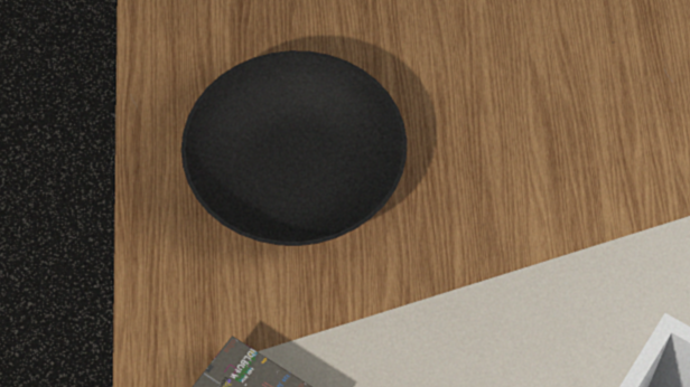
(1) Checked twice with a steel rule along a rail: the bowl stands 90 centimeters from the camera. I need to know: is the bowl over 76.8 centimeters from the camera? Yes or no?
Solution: Yes.
